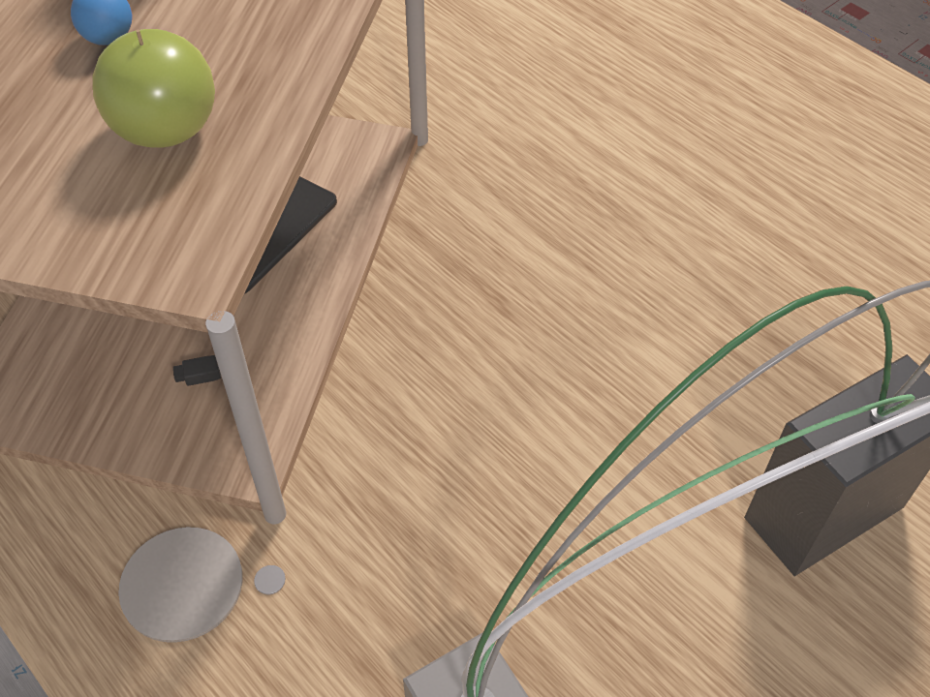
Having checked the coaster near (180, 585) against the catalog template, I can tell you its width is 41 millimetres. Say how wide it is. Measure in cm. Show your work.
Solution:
Physical size ≈ 4.1 cm (as stated)
Answer: 4.1 cm
